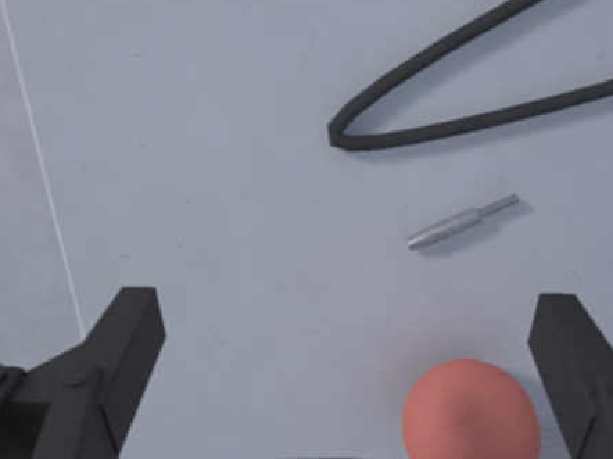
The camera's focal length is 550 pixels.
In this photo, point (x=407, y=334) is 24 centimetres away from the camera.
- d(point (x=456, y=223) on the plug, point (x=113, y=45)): 14 centimetres
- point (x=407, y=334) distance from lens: 24 centimetres
